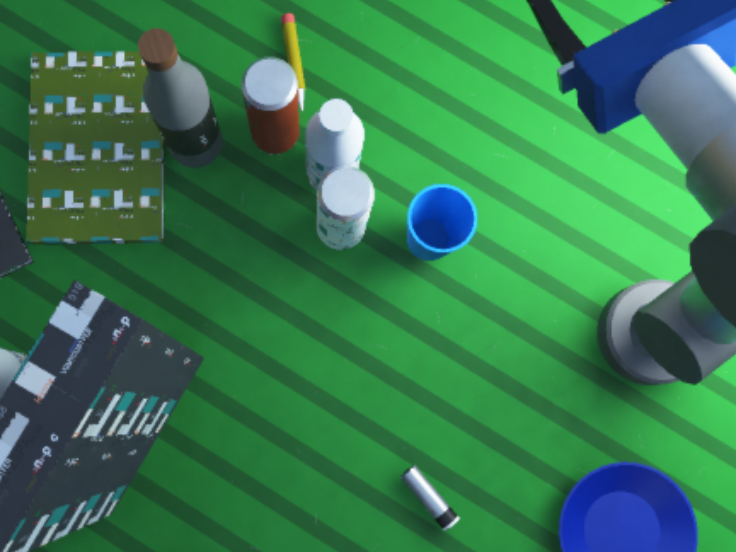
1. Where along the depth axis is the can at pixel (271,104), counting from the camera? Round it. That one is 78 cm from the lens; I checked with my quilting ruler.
78 cm from the camera.
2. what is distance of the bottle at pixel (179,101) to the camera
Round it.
The depth is 75 cm.
